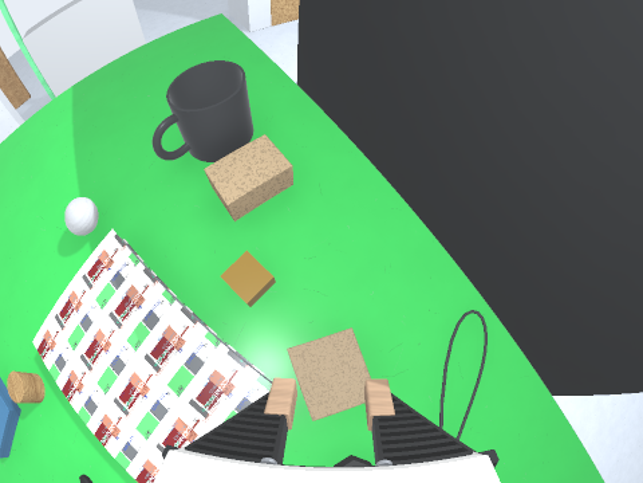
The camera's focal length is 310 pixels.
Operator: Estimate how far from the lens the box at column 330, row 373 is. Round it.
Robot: 23 cm.
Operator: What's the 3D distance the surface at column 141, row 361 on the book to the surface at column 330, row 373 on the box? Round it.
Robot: 16 cm.
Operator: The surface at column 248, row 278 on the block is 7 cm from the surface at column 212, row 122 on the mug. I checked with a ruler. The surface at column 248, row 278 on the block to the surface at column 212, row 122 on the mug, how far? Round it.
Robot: 7 cm.
